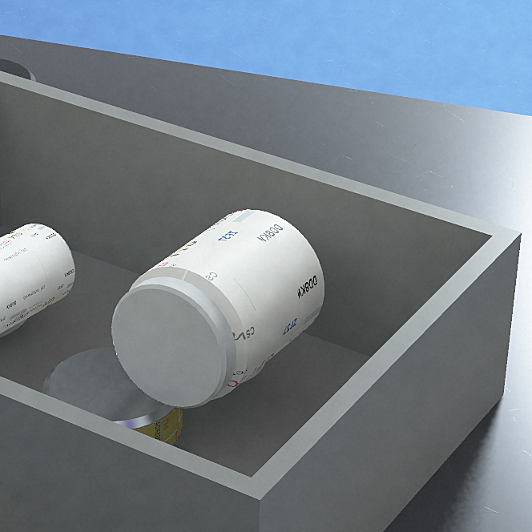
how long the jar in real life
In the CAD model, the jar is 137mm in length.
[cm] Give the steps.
Real size = 13.7 cm, as given
No estimate is needed, so the answer is 13.7 cm.
